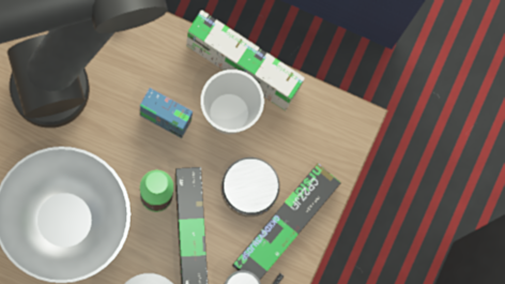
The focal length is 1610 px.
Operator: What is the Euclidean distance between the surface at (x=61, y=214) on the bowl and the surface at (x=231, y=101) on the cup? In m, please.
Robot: 0.3
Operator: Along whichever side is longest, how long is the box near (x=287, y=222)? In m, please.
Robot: 0.19
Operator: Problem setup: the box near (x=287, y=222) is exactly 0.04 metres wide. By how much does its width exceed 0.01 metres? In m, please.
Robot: 0.03
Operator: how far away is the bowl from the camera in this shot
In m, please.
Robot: 2.19
